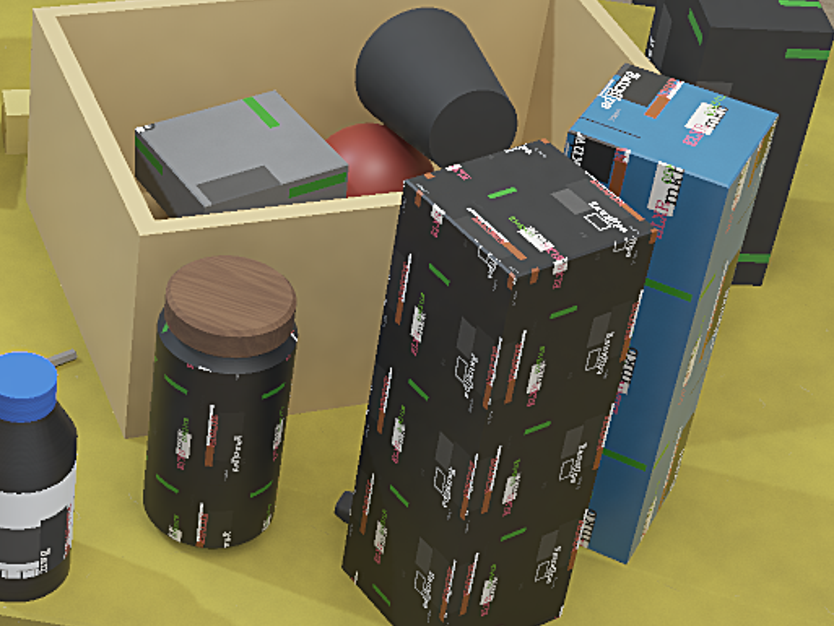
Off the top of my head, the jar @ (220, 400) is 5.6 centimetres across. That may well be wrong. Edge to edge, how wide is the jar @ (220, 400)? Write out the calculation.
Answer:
Distance from the camera: about 93.6 cm
Endpoints: (151, 396), (287, 407)
Size in pixels = sqrt((287 - 151)^2 + (407 - 396)^2) = 136 px
Focal length: about 2170 px
True size = distance from the camera * size in pixels / focal length = 93.6 * 136 / 2170 = 5.9 cm
